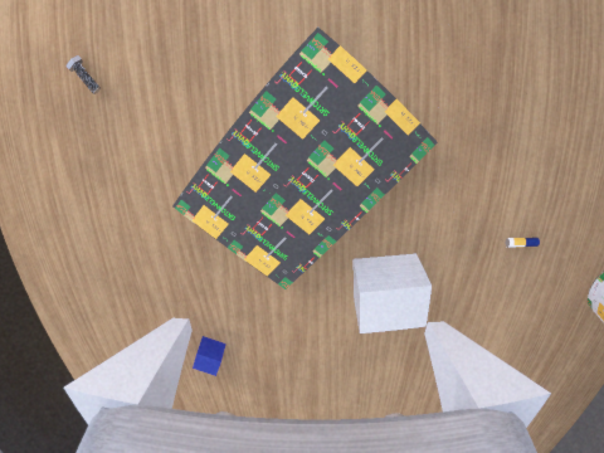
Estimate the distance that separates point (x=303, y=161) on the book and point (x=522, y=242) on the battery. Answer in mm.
258 millimetres.
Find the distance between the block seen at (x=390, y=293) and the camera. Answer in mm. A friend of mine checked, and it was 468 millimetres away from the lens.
468 millimetres.
